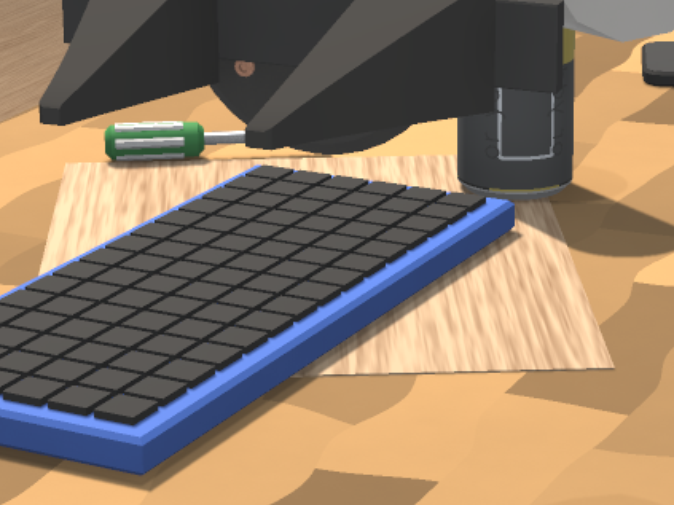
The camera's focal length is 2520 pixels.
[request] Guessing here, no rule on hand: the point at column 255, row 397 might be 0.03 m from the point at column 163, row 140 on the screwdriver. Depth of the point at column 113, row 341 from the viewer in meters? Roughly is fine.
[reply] Somewhere near 0.93 m.
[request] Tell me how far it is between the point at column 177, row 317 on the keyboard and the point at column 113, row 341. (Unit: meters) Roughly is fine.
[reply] ~0.03 m
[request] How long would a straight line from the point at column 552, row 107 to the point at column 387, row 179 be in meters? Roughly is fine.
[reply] roughly 0.09 m
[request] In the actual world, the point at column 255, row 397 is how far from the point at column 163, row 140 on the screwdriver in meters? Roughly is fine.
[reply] It comes to 0.31 m.
